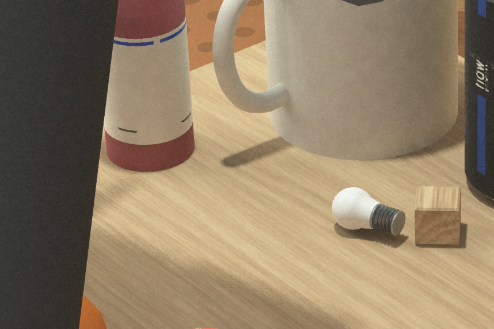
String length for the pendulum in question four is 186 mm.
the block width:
20 mm
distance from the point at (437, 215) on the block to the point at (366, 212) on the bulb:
33 mm
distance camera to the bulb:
1150 mm
